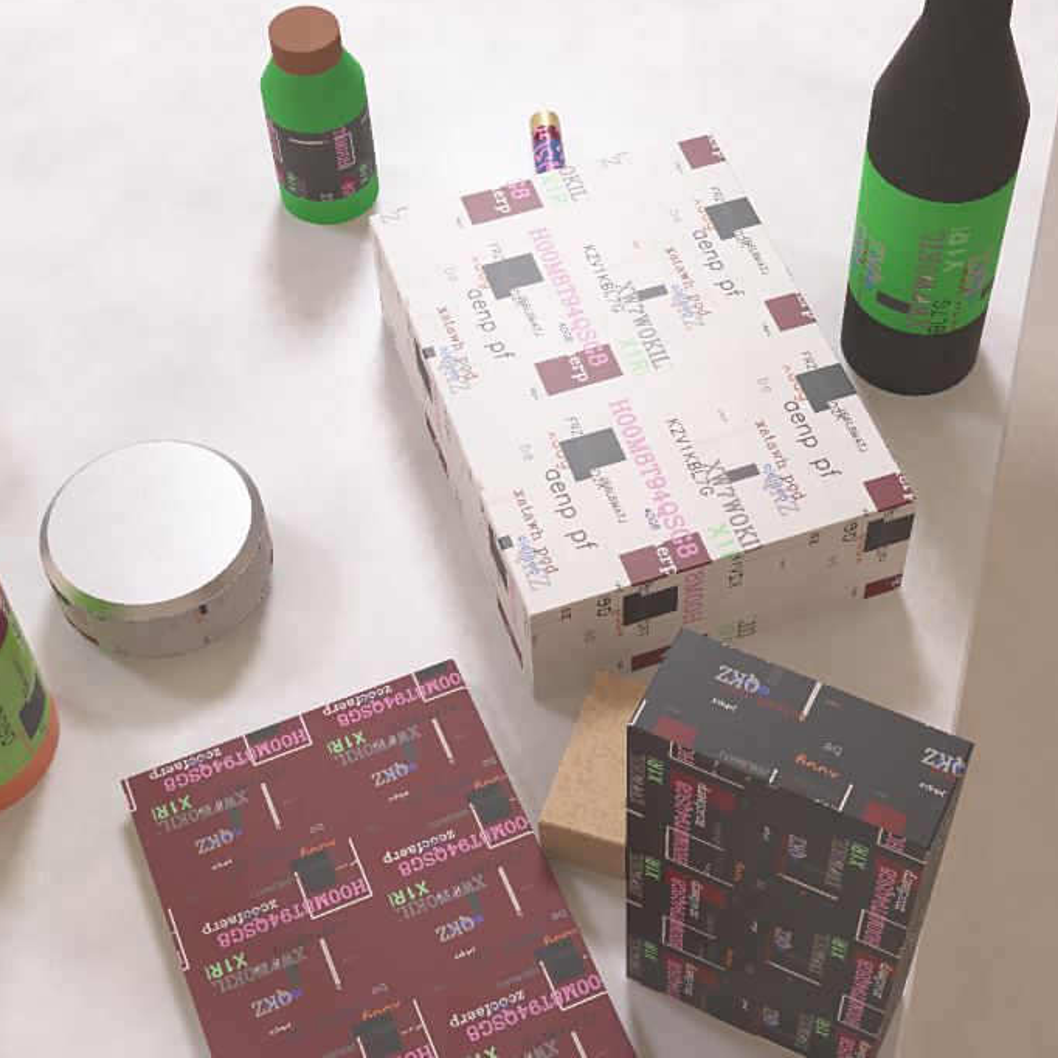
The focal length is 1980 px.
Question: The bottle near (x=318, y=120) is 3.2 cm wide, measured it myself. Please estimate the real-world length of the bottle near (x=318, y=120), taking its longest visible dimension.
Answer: approximately 7.3 cm

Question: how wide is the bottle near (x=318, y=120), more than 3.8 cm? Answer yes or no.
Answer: no

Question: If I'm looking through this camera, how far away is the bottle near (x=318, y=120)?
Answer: approximately 61.8 cm

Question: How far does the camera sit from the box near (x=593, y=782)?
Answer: approximately 51 cm

